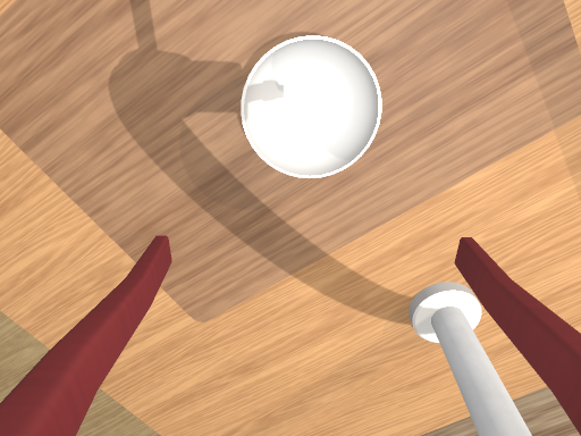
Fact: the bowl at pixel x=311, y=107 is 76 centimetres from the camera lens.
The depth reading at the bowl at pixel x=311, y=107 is 76 centimetres.
